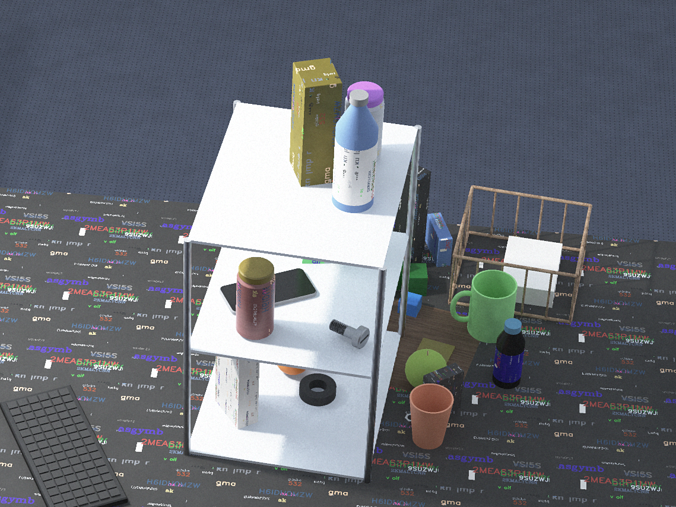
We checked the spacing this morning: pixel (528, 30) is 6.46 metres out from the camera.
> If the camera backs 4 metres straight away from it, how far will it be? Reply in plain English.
It works out to 10.46 metres.
